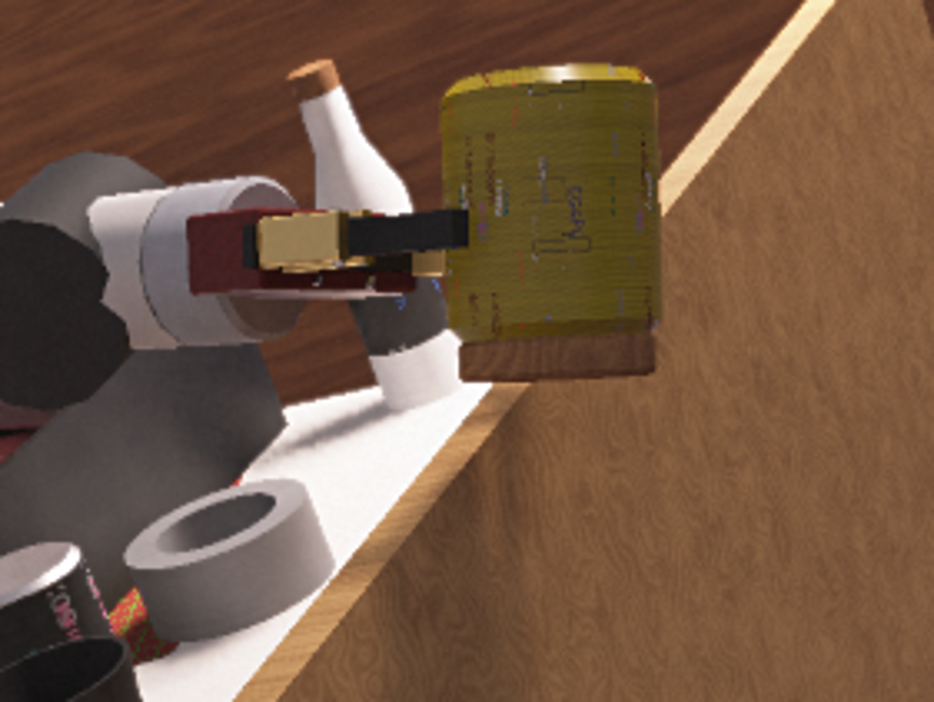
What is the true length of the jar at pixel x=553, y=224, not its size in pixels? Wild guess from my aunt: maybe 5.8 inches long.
4.3 inches, roughly.
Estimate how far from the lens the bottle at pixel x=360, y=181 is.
Its depth is about 71.9 inches.
